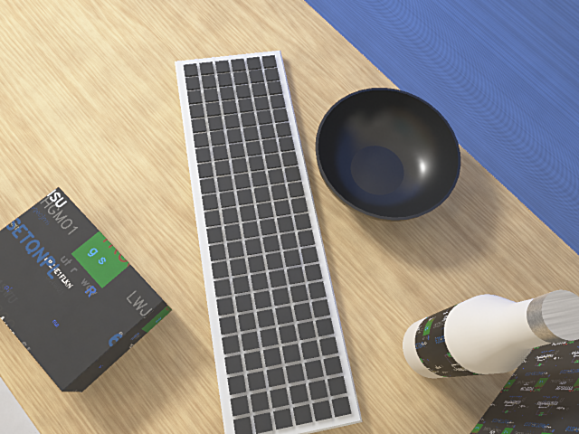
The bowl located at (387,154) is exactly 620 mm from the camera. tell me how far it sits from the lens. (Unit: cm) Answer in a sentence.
It's 62cm away.
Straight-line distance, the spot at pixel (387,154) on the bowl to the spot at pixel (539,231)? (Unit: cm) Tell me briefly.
Straight line: 21cm.
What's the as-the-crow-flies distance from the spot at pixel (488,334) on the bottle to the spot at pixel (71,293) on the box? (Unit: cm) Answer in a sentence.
It comes to 37.9cm.
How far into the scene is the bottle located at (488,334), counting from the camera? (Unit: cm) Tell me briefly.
Depth: 37.3cm.
